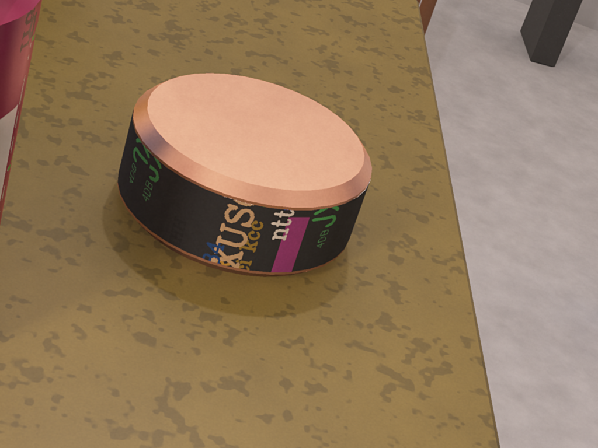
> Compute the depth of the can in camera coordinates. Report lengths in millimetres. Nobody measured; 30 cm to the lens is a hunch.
419mm from the camera.
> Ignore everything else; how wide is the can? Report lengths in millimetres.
About 82mm.
